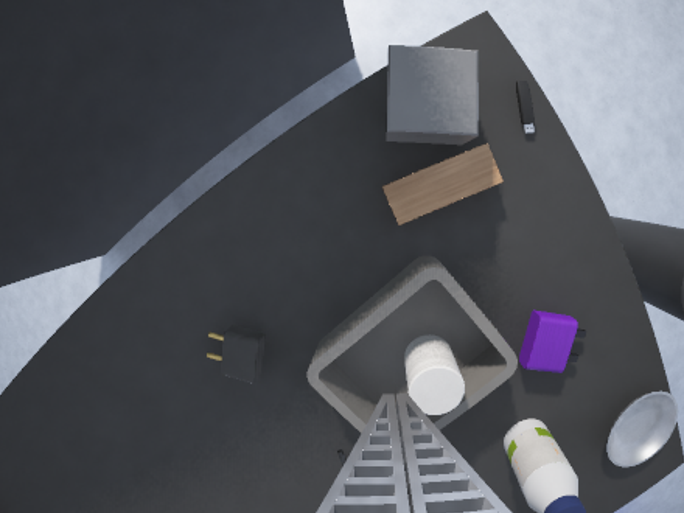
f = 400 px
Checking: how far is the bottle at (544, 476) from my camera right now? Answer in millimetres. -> Around 239 mm.
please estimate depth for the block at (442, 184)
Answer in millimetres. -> Around 271 mm.
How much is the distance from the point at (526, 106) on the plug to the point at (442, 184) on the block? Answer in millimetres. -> Around 93 mm.
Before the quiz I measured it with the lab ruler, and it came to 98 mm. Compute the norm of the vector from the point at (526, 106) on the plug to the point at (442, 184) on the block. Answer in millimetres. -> 98 mm.
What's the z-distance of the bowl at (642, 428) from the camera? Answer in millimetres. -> Around 316 mm.
